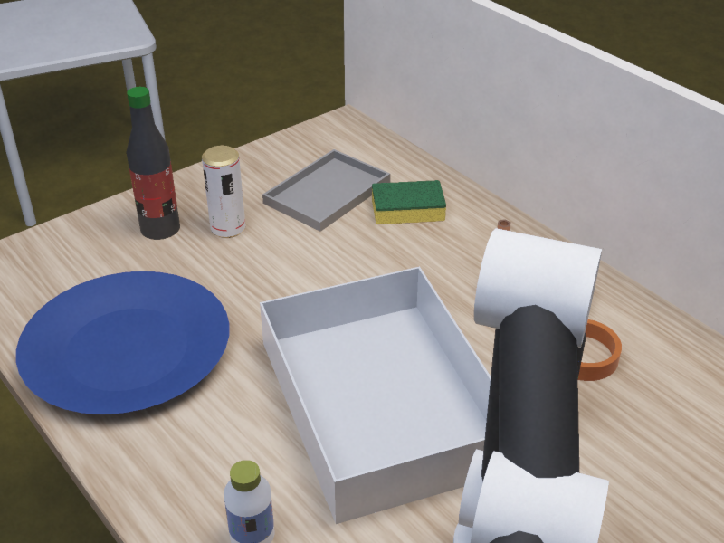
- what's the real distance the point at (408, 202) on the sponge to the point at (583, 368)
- 40.4 cm
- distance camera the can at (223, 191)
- 137.8 cm
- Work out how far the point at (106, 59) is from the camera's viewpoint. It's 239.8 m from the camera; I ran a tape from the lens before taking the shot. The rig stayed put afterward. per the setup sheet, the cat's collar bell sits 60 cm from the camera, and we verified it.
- That 239.8 m doesn't fit this picture. I'd estimate 239.8 cm.
